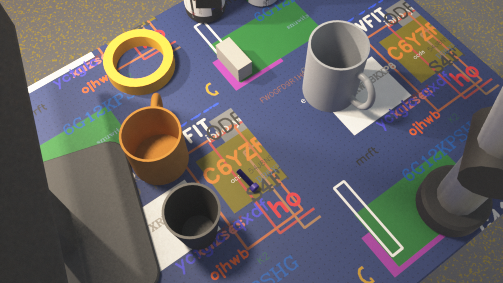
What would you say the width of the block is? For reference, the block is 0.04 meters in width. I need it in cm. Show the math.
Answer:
Actual size = 4.0 cm (given)
No estimate is needed, so the answer is 4.0 cm.
